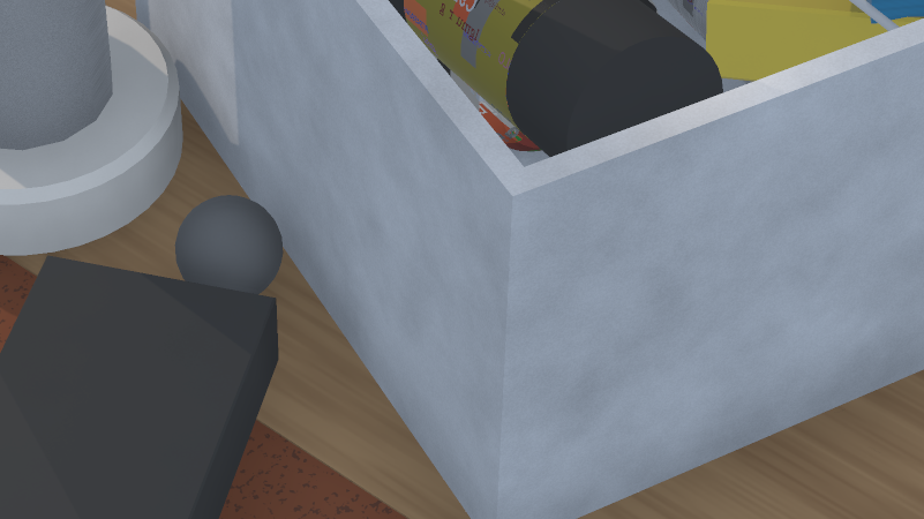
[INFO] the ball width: 39mm
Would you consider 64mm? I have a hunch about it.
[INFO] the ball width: 39mm
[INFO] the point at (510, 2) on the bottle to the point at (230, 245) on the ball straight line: 144mm
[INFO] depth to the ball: 922mm
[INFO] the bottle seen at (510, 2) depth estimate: 859mm
